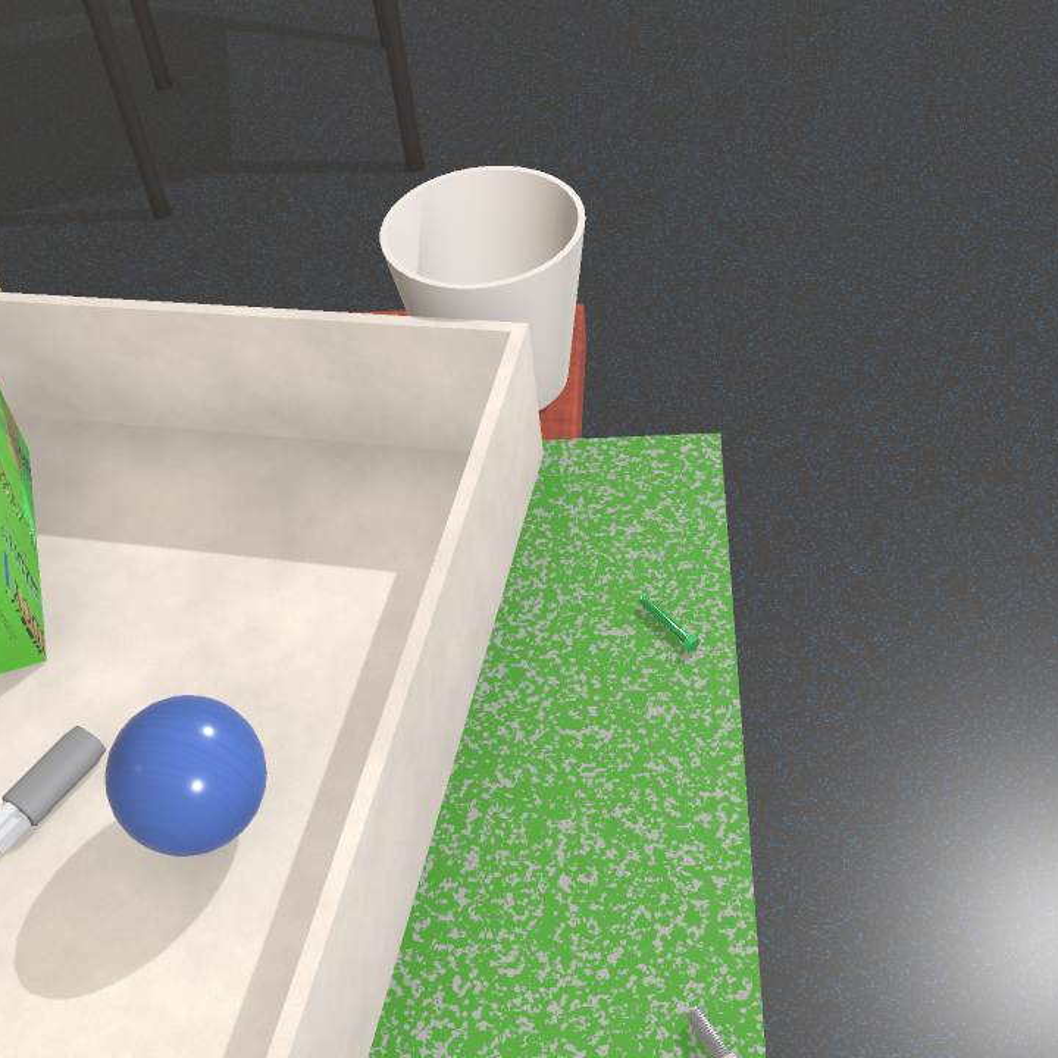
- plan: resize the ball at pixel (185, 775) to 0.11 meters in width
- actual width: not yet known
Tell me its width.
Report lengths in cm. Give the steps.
Distance from the camera ≈ 50.2 cm
Edges: (113, 811), (258, 739)
Size in pixels = √((258 − 113)² + (811 − 739)²) = 162 px
Focal length ≈ 1450 px
Physical size = distance from the camera × size in pixels / focal length = 50.2 × 162 / 1450 = 5.6 cm
